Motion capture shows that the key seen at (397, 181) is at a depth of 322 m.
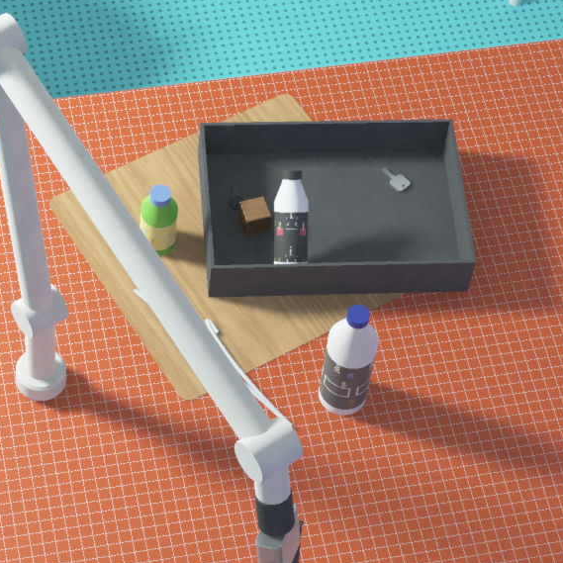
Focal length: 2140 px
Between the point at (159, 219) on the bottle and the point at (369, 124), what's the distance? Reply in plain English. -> They're about 37 centimeters apart.
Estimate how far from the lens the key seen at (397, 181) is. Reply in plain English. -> About 322 centimeters, going by the photo. Is 322 m a typo?
